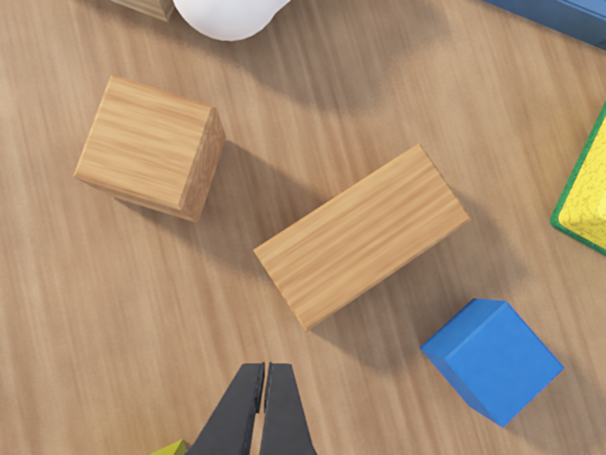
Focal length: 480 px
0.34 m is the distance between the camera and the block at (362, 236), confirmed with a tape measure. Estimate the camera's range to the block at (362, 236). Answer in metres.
0.34 m
